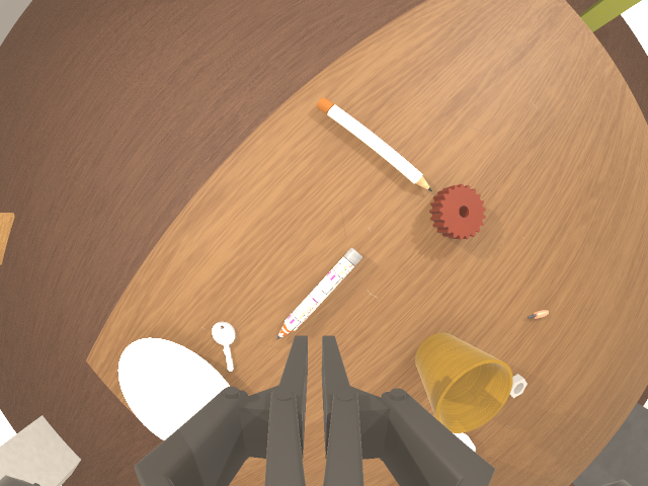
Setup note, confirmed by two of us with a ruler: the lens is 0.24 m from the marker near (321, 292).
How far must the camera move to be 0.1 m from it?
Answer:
0.14 m
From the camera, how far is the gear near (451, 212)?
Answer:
0.226 m
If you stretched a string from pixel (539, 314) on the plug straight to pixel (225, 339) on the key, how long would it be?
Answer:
0.364 m
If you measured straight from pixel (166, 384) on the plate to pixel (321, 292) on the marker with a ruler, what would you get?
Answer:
0.224 m
